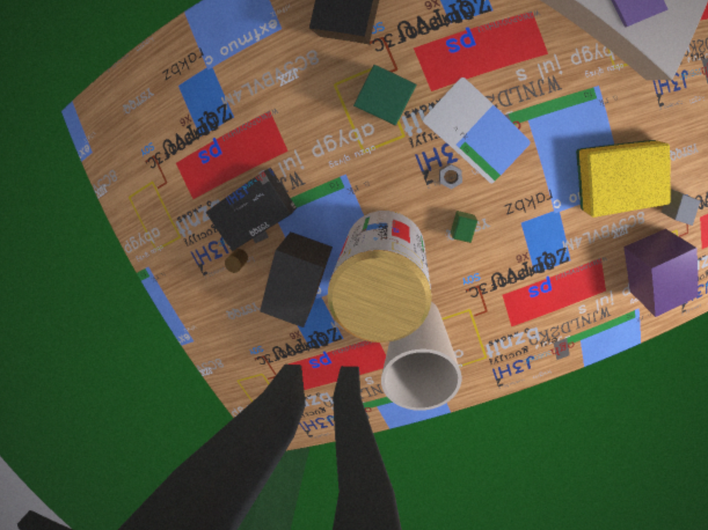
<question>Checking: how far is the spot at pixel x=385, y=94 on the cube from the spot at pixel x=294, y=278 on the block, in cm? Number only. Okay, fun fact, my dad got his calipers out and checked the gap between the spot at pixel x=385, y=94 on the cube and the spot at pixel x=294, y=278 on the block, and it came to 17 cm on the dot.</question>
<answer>17</answer>
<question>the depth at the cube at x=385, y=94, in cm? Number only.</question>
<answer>28.7</answer>
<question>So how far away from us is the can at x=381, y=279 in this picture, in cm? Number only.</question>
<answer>26.9</answer>
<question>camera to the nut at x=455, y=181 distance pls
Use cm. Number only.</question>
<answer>33.7</answer>
